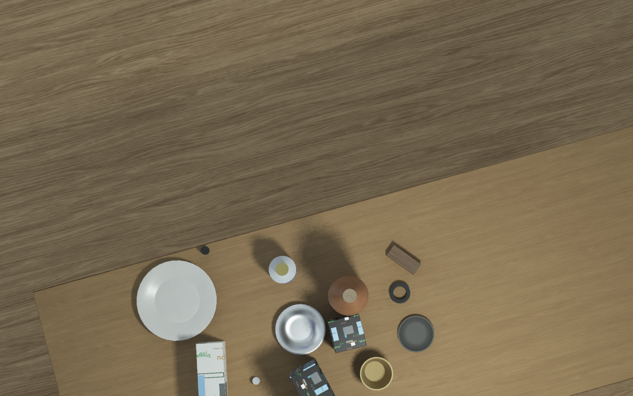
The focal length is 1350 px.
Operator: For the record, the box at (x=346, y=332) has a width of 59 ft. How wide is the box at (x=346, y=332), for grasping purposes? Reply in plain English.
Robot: It looks closer to 0.2 ft, so I'd double-check that 59 ft.
